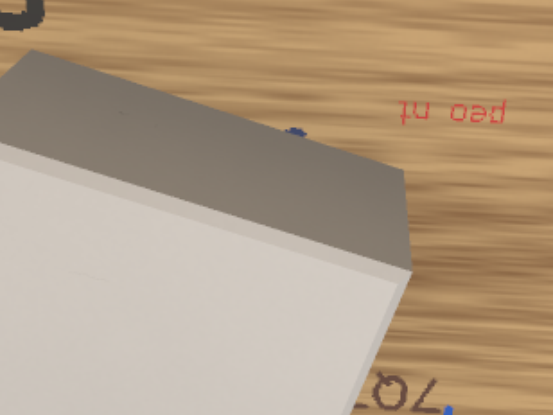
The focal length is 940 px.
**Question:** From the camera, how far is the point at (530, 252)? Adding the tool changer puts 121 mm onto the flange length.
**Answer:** 123 mm

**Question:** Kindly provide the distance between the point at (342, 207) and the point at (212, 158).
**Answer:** 15 mm

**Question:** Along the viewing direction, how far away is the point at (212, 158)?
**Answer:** 104 mm

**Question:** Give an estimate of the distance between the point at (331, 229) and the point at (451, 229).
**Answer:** 30 mm

